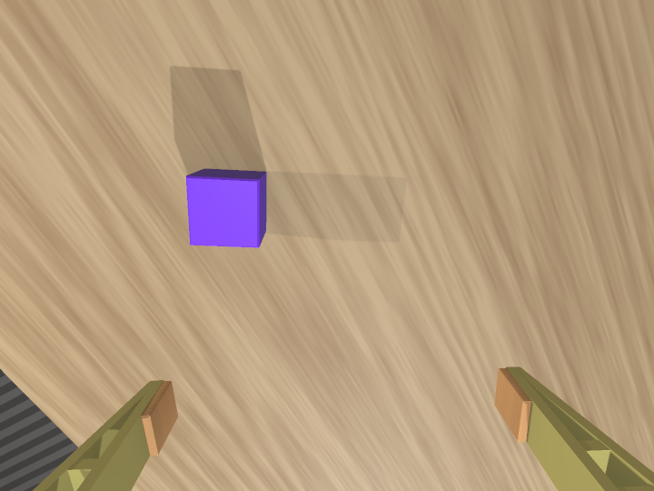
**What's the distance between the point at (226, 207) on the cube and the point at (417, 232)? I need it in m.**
About 0.132 metres.

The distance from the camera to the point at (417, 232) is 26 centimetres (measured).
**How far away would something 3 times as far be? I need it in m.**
0.78 metres.

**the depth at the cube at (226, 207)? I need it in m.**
About 0.208 metres.

